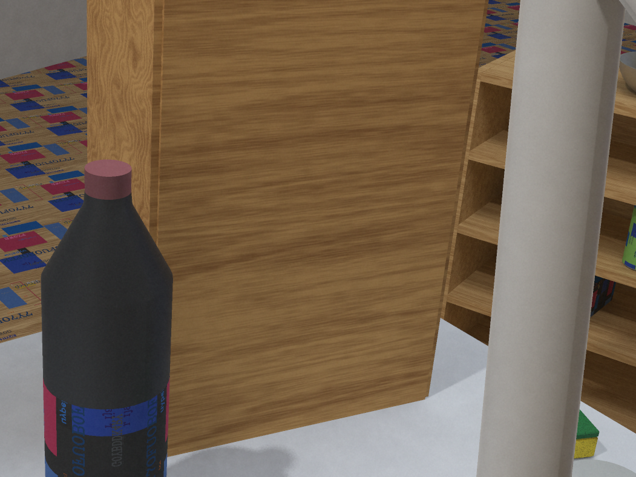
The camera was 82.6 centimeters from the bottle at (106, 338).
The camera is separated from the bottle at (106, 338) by 82.6 centimeters.
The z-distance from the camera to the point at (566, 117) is 53.9 centimeters.
